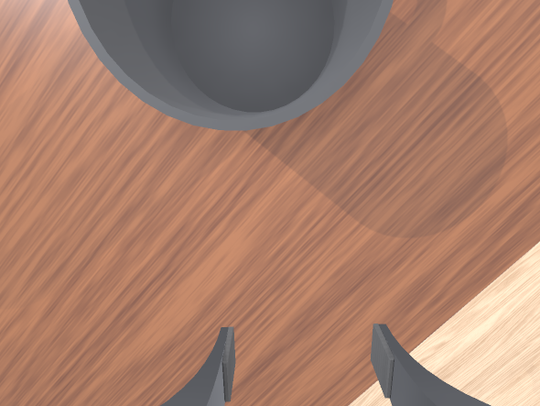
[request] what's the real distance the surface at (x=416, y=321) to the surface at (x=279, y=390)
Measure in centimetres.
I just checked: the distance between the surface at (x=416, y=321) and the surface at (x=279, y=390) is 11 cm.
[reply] 11 cm
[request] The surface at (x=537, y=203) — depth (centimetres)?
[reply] 21 cm
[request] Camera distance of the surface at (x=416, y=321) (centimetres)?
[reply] 24 cm
